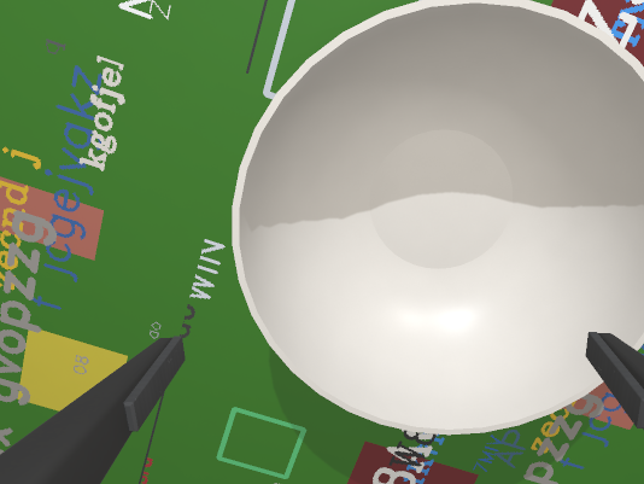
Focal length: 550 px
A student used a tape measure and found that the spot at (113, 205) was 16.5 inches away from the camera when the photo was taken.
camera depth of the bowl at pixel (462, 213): 15.4 inches
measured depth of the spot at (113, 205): 16.5 inches
